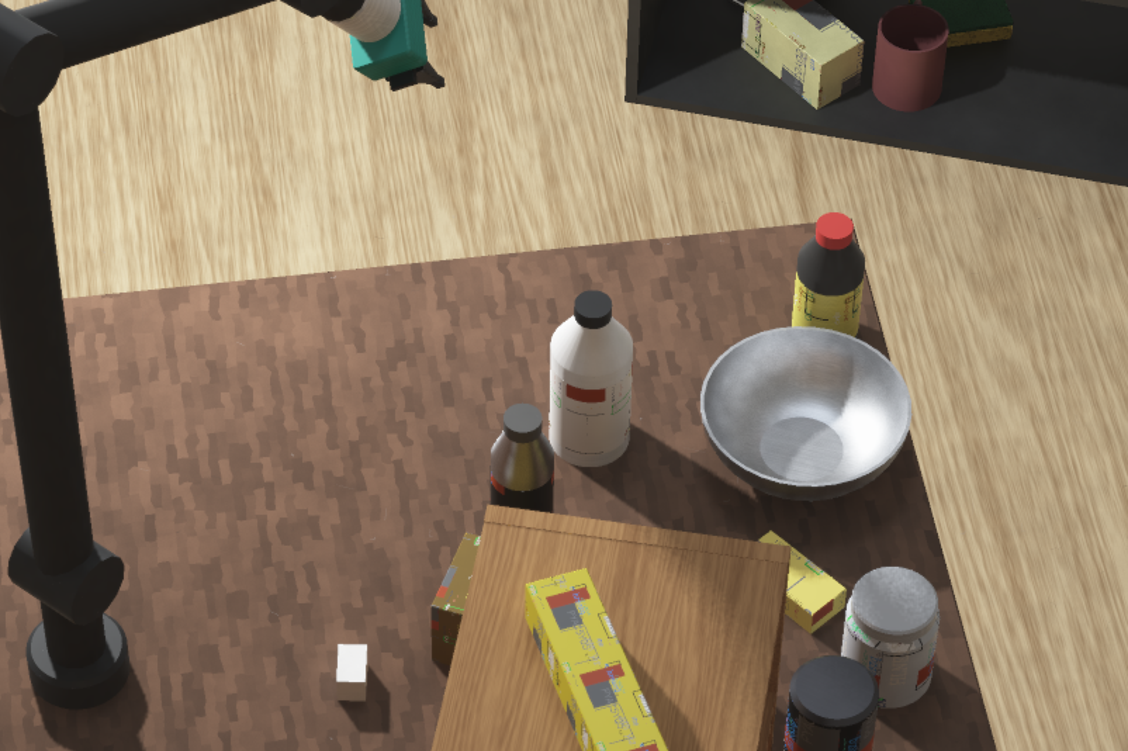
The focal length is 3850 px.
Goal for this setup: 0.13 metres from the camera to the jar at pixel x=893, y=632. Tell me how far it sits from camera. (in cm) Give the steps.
Physical size: about 6.9 cm
Edge pixels: (844, 631), (935, 643)
Size in the image = sqrt((935 - 844)^2 + (643 - 631)^2) = 92 px
Distance = focal length * physical size / size in the image = 3850 * 6.9 / 92 = 288.8 cm
